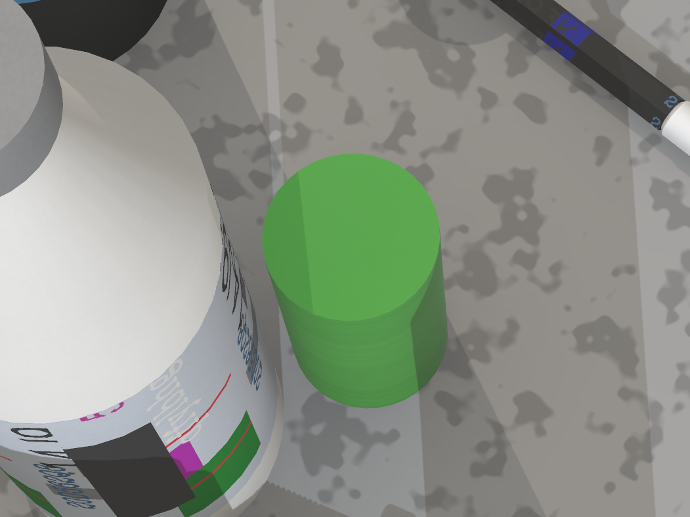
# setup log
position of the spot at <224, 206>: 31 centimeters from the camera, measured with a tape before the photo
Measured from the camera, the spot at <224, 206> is 31 centimeters away.
